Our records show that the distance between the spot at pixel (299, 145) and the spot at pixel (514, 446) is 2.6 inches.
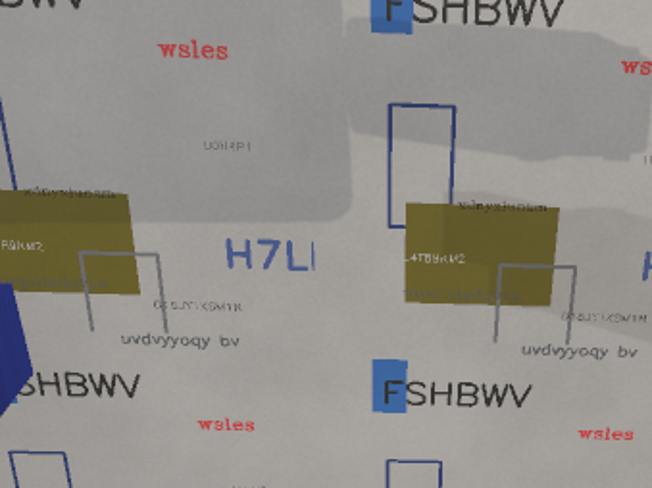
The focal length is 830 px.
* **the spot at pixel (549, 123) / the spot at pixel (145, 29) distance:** 2.3 inches.
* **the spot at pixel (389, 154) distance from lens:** 4.9 inches.
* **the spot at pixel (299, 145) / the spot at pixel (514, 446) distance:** 2.6 inches.
